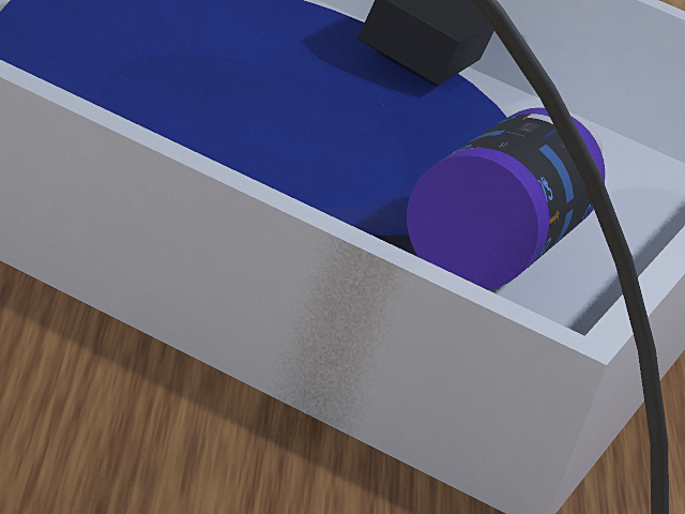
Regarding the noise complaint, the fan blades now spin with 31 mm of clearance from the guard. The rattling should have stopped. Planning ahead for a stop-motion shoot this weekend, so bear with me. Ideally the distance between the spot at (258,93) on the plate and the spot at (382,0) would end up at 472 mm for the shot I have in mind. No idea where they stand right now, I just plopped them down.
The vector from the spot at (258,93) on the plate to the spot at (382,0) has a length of 79 mm.
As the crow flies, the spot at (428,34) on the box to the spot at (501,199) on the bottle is 223 mm.
